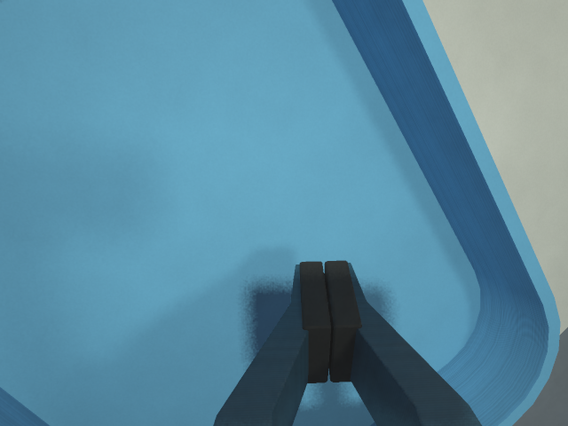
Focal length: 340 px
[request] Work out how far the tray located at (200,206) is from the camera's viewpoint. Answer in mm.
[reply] ~139 millimeters
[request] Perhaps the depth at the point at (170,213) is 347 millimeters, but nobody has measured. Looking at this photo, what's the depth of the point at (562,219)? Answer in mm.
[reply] ~181 millimeters
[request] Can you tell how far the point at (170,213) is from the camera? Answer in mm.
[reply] ~138 millimeters
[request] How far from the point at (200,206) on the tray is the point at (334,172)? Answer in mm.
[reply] ~59 millimeters
